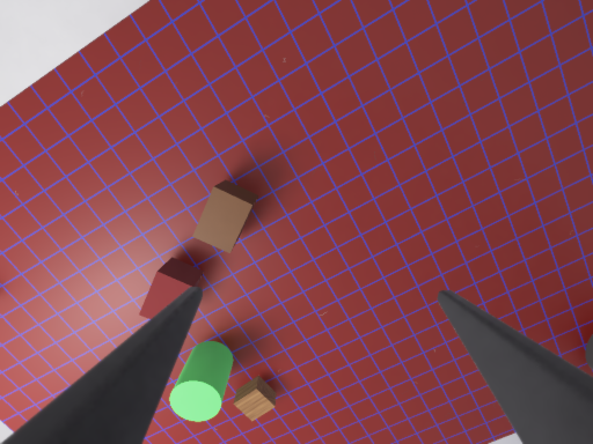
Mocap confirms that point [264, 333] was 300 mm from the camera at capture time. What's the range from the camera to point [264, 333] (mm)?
300 mm.
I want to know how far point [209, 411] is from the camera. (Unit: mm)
It's 261 mm away.
